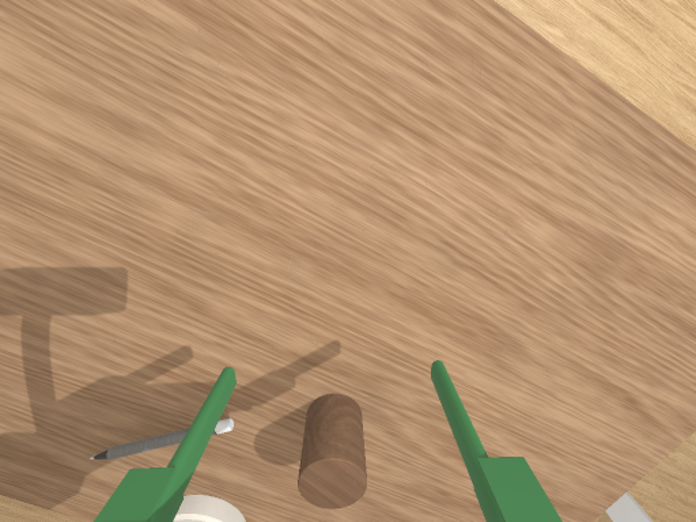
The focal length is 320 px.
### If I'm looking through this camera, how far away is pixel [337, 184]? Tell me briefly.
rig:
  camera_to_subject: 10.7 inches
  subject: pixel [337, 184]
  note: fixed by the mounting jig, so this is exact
Using the given value, 10.7 inches.

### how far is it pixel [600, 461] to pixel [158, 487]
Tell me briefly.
18.8 inches

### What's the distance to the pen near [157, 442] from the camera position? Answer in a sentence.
The camera is 13.5 inches from the pen near [157, 442].

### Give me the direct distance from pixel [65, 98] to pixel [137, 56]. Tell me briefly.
Straight line: 2.6 inches.

